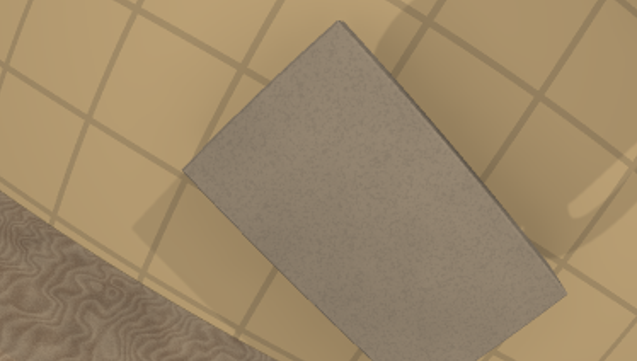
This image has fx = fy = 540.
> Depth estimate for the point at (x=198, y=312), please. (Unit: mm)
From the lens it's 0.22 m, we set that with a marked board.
220 millimeters
